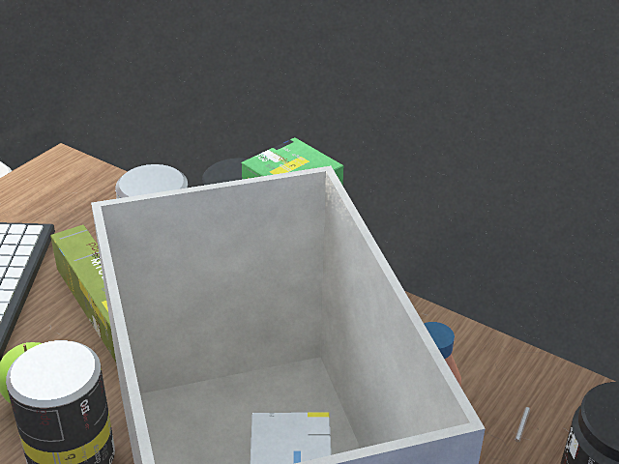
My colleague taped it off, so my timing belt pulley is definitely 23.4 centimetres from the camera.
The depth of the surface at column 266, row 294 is 83.5 centimetres.
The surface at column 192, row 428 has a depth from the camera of 82.9 centimetres.
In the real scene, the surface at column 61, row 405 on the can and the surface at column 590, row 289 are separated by 172 centimetres, point to point.
